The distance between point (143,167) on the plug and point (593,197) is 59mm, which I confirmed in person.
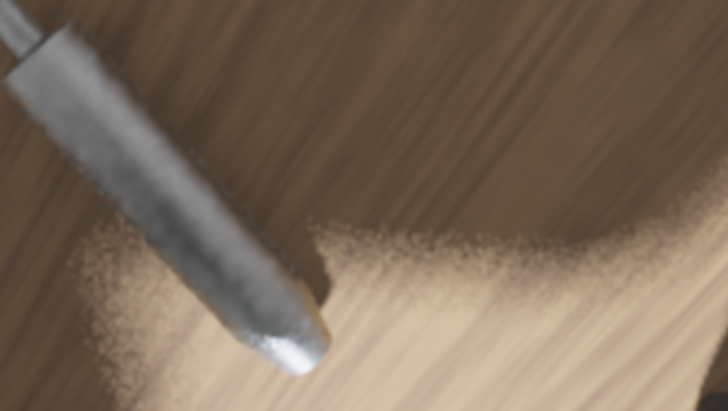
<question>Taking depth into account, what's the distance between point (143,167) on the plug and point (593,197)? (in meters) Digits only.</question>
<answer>0.059</answer>
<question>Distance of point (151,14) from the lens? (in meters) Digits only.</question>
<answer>0.126</answer>
